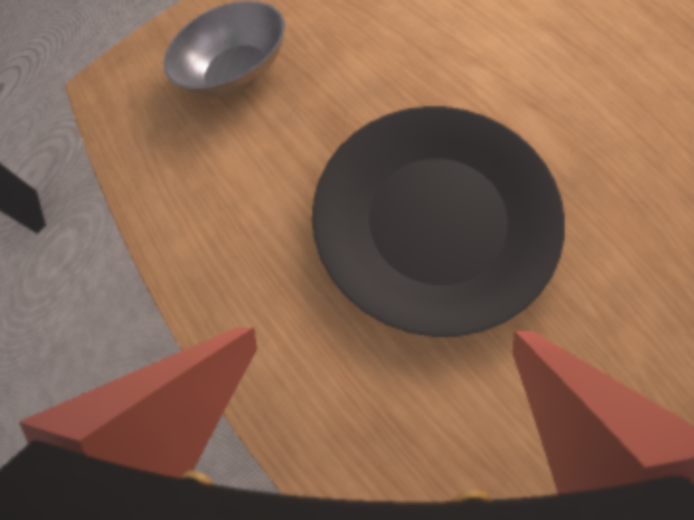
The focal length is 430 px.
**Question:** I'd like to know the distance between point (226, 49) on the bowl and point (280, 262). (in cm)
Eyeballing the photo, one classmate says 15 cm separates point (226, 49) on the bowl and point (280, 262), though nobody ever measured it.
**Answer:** It's about 25 cm.

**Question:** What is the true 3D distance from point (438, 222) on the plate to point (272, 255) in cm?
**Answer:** Somewhere around 12.9 cm.

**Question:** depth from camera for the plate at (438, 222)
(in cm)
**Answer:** About 31.8 cm.

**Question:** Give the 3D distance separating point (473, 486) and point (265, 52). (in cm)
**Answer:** They're about 42.3 cm apart.

